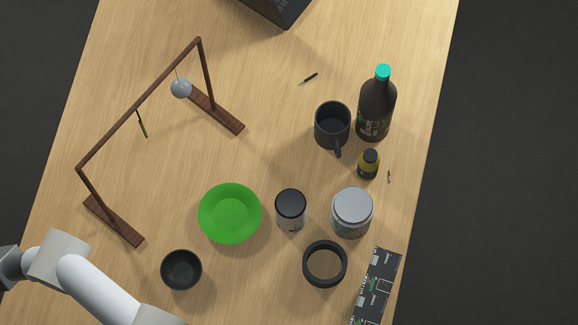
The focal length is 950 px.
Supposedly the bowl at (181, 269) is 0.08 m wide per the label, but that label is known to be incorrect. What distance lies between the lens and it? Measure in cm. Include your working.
True size ≈ 8.9 cm
Opposite edges: (160, 269), (202, 269)
Apparent size = 202 - 160 = 42 px
Depth = focal length × true size / apparent size = 950 × 8.9 / 42 = 201.3 cm
